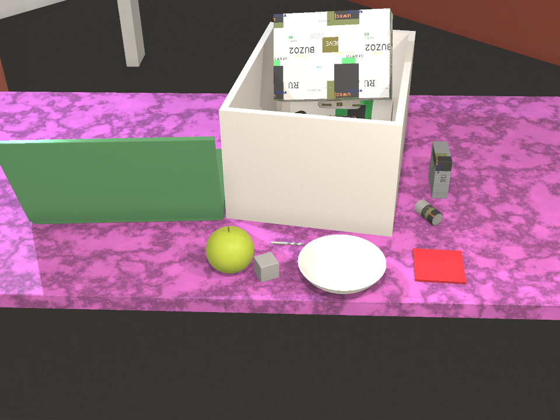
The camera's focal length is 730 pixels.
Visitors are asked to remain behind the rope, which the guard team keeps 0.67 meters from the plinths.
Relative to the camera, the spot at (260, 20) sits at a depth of 4.325 meters.
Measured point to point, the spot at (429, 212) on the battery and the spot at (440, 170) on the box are 0.091 meters apart.
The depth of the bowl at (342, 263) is 1.206 meters.
